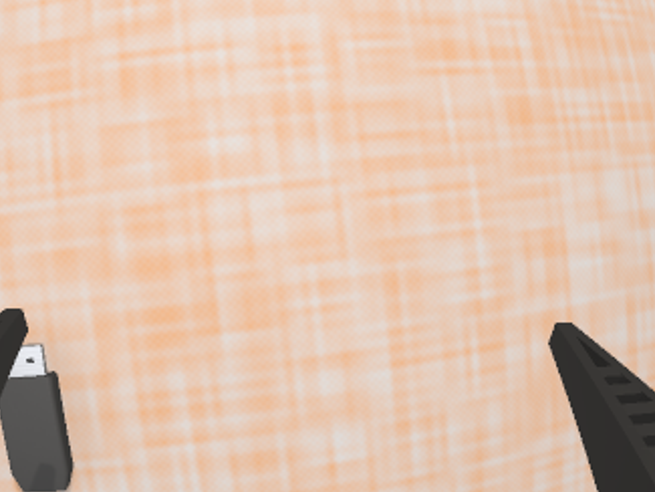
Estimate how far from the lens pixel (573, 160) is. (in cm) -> 19cm.
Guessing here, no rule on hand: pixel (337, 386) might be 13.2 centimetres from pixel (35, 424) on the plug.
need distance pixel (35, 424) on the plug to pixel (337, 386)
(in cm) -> 9cm.
